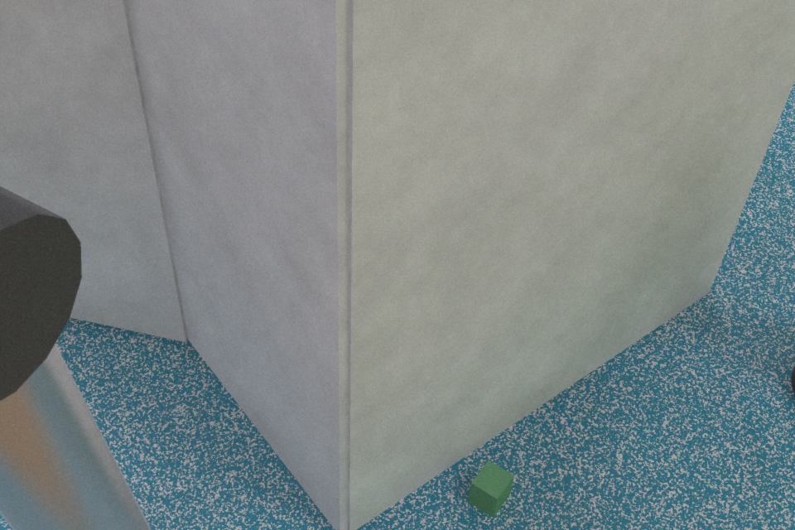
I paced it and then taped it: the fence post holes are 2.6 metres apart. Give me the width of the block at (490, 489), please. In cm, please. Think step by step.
Distance from the camera ≈ 99.6 cm
Endpoints: (474, 477), (506, 499)
Apparent span = √((506 − 474)² + (499 − 477)²) = 39 px
Focal length ≈ 1180 px
True span = distance from the camera × apparent span / focal length = 99.6 × 39 / 1180 = 3.3 cm
